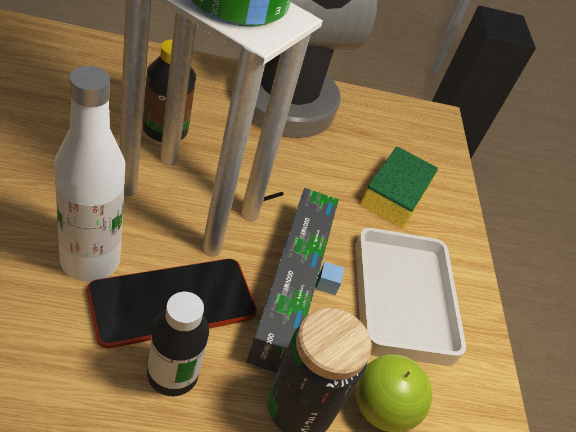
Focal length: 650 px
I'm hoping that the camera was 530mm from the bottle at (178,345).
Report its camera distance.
536mm
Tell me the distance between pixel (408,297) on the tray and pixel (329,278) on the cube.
99mm
